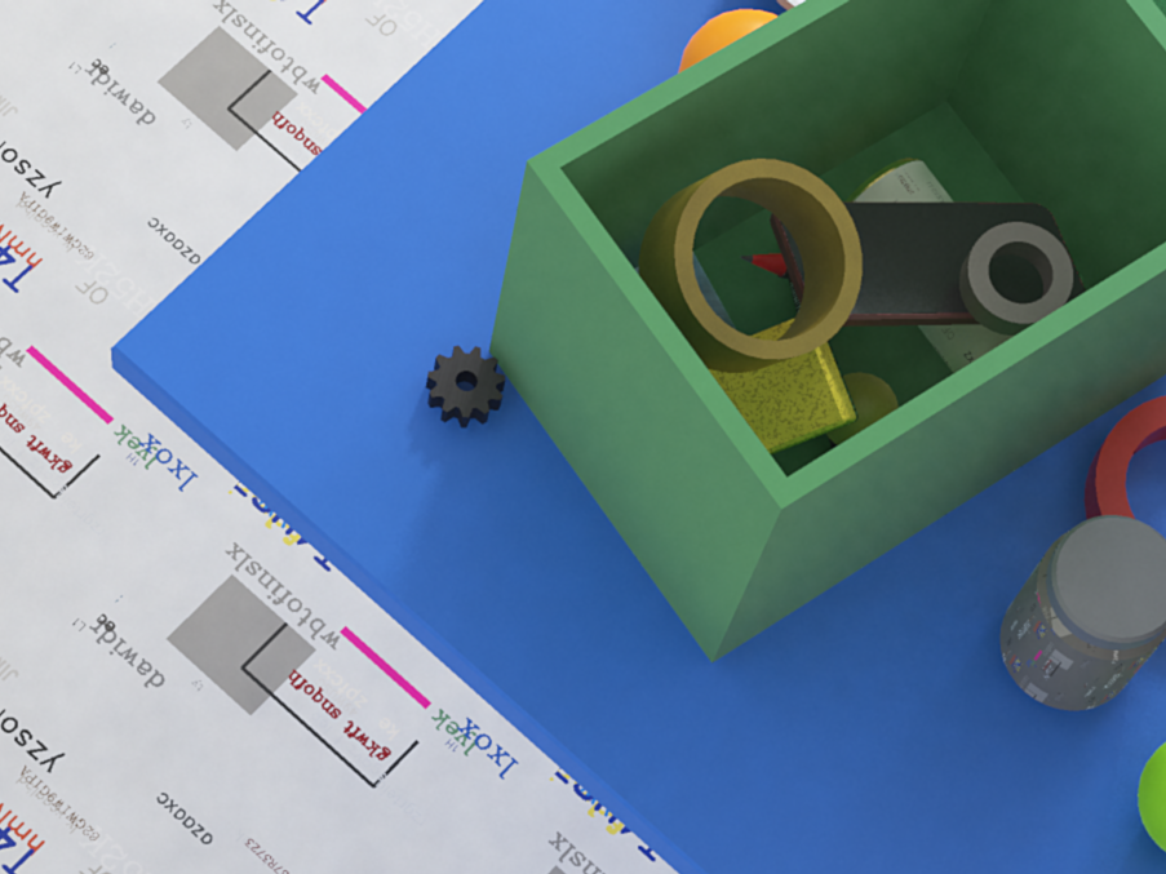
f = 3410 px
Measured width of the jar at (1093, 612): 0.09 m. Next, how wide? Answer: 0.09 m
